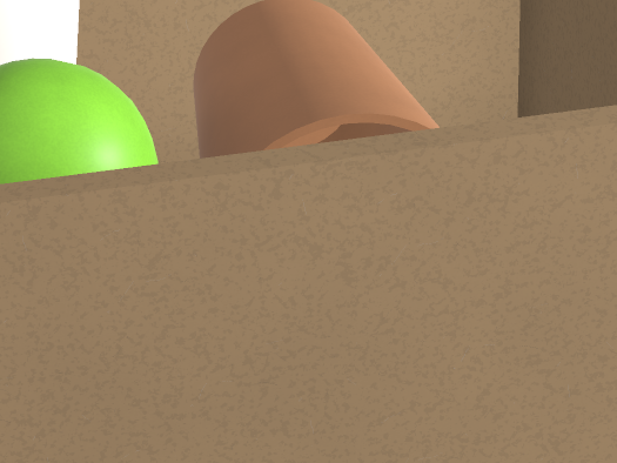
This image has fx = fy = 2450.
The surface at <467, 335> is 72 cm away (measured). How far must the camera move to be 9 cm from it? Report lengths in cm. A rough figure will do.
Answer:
Going by the figure you gave, it's 63 cm.
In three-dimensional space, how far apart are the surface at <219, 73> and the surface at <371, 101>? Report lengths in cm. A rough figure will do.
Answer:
I get 8 cm.
